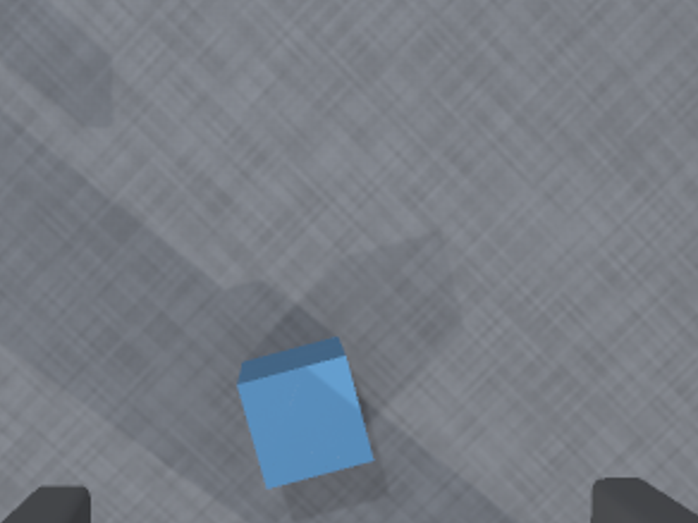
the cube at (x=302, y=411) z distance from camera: 0.228 meters
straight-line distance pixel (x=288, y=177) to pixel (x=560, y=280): 0.093 meters
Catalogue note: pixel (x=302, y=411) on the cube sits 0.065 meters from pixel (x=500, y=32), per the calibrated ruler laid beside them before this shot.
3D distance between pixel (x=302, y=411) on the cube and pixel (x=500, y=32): 0.065 meters
